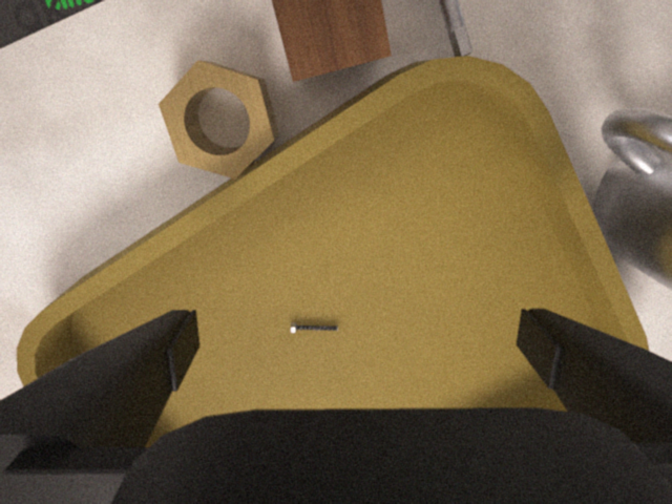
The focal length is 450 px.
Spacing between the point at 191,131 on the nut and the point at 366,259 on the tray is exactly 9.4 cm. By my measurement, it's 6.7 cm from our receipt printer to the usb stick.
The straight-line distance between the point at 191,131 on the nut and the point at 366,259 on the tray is 9.4 cm.
